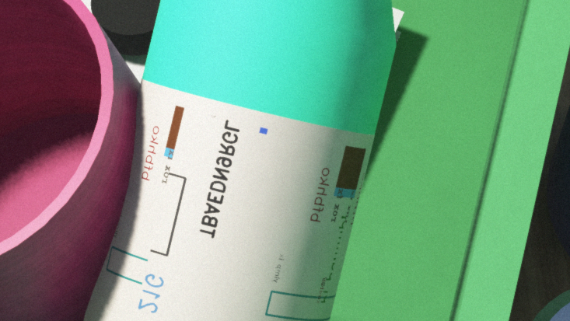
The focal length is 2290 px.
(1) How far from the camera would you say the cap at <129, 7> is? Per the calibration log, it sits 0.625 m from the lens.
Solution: 0.625 m
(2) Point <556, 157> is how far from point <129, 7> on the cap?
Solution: 0.123 m
